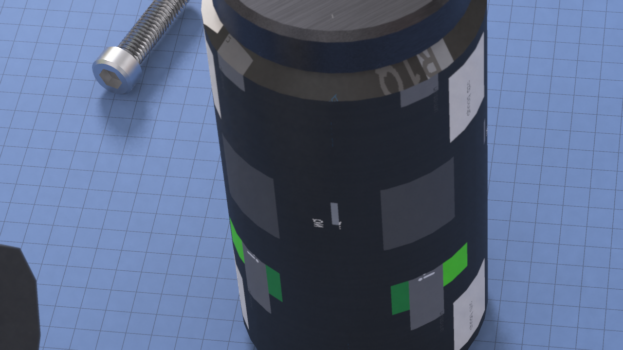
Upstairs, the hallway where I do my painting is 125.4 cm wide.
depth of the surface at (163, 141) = 74.3 cm
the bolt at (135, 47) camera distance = 75.7 cm
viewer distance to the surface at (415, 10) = 56 cm
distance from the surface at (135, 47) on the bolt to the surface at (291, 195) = 17.2 cm
